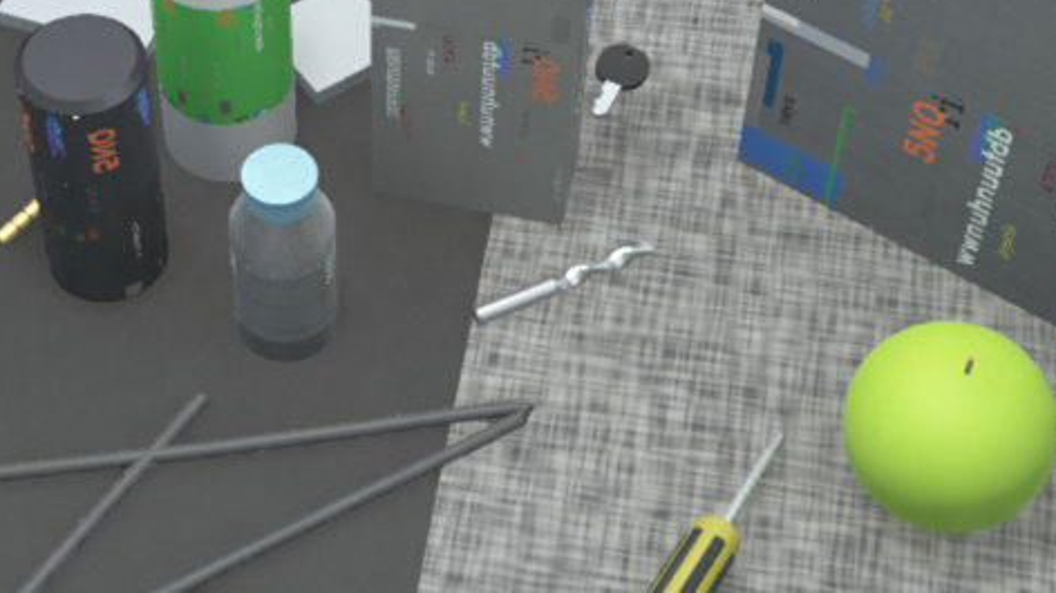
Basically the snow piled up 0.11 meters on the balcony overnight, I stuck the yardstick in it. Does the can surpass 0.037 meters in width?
Yes
